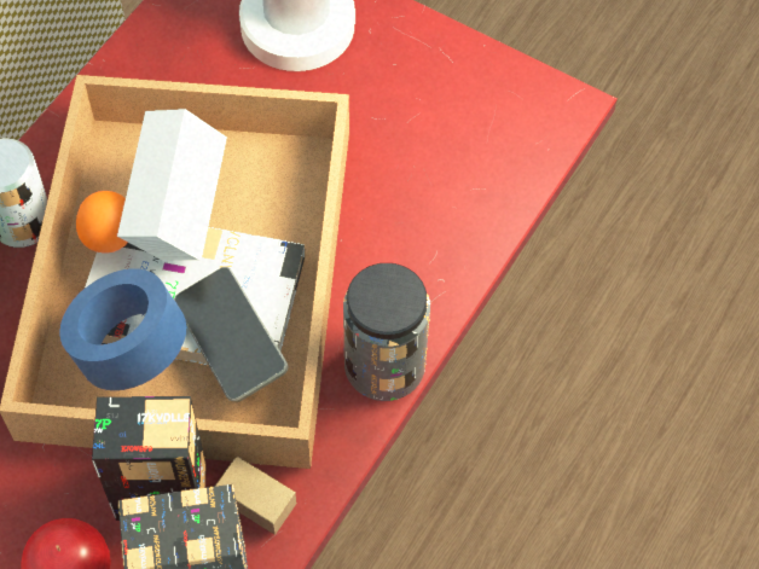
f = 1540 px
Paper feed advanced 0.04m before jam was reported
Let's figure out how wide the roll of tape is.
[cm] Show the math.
Depth ≈ 148.5 cm
Opposite edges: (75, 362), (171, 298)
Size in pixels = √((171 − 75)² + (362 − 298)²) = 115 px
True size = depth × size in pixels ÷ focal length = 148.5 × 115 ÷ 1540 = 11.1 cm
